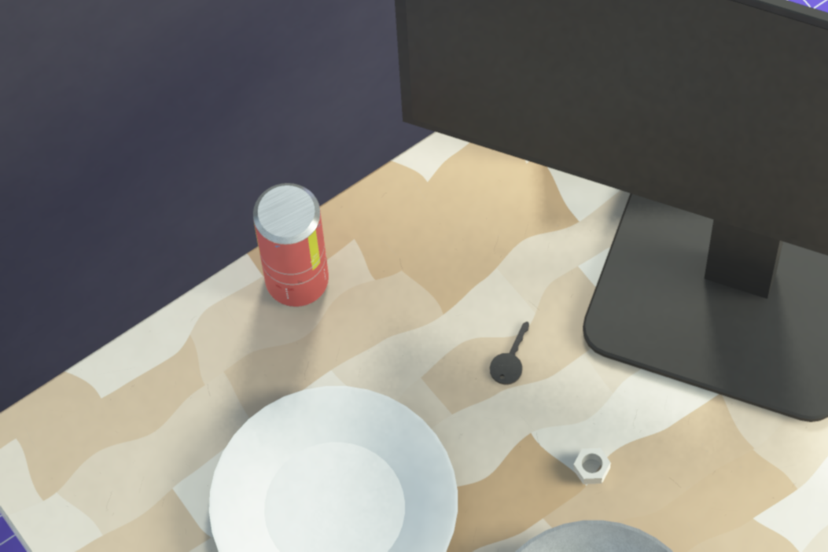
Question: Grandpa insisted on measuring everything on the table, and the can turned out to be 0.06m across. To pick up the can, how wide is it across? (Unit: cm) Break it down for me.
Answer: Physical span = 6.0 cm (your figure)
Answer: 6.0 cm
